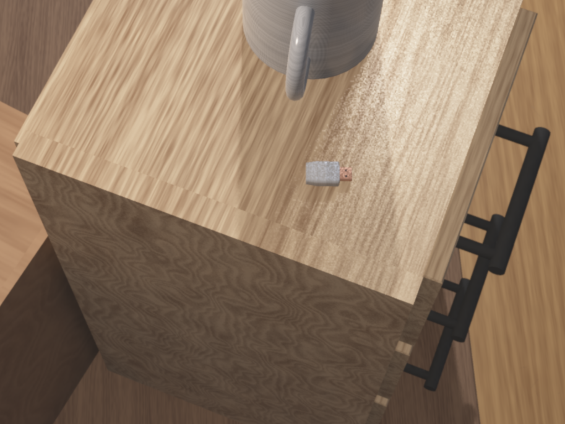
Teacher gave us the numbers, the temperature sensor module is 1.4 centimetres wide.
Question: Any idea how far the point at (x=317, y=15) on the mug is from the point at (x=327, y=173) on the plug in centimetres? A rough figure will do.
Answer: 9

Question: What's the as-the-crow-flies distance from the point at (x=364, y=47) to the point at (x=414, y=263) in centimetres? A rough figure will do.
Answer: 13

